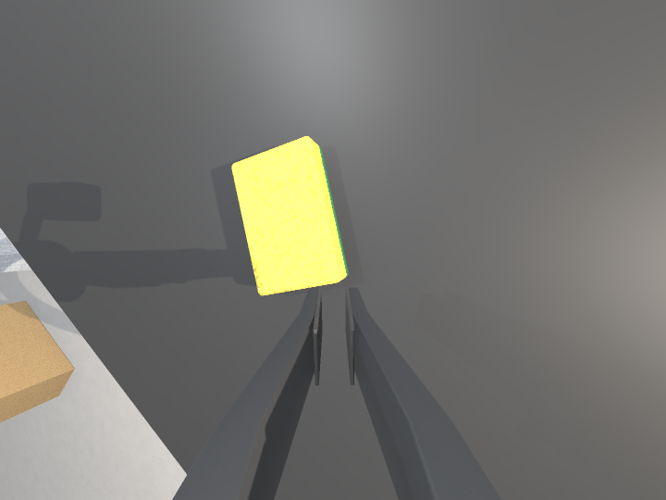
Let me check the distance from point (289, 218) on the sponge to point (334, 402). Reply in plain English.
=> Roughly 16 cm in a straight line.
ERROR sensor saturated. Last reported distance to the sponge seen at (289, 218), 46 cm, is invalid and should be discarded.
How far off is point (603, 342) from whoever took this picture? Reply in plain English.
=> It's roughly 16 cm from the lens.
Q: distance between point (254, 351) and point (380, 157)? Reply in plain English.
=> I'd say 21 cm.
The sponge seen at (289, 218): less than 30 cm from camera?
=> yep
